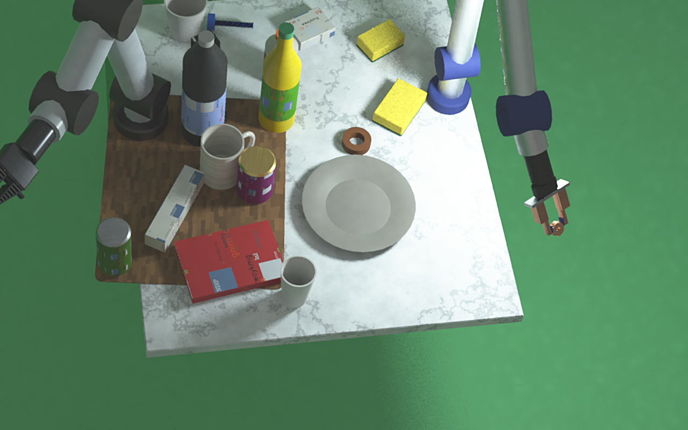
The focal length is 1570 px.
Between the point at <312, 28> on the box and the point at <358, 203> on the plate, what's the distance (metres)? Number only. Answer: 0.44
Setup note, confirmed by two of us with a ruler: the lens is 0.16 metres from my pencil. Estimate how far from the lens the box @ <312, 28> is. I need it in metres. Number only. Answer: 3.4
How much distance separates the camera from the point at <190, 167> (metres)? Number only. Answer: 3.16
